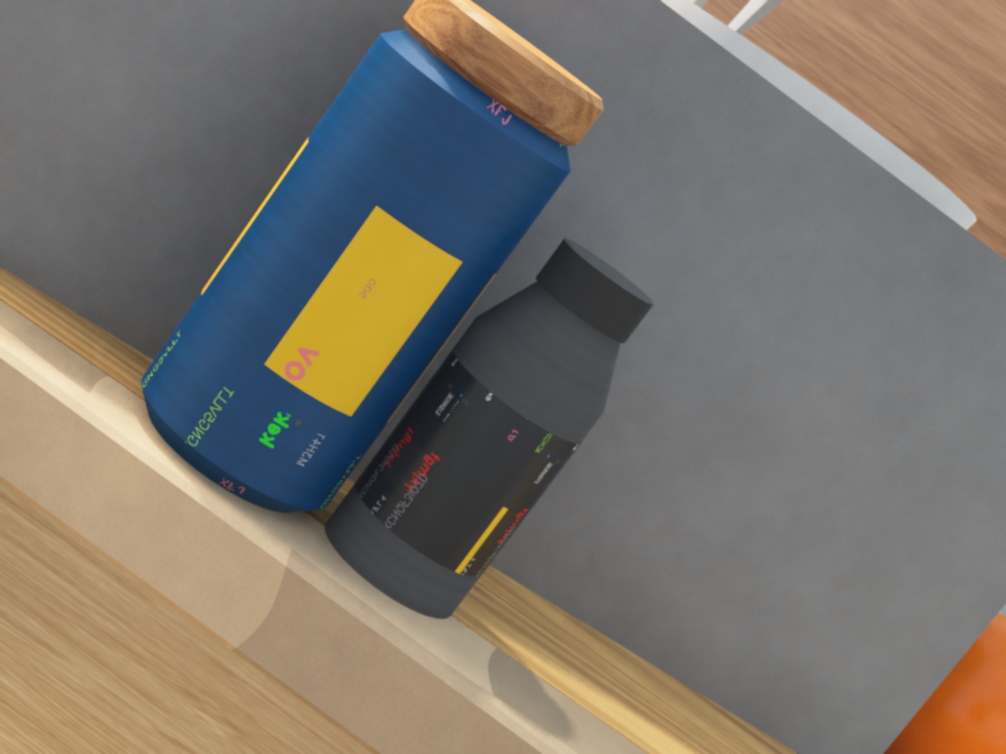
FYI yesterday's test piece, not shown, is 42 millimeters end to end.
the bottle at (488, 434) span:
106 millimeters
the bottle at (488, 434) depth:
495 millimeters
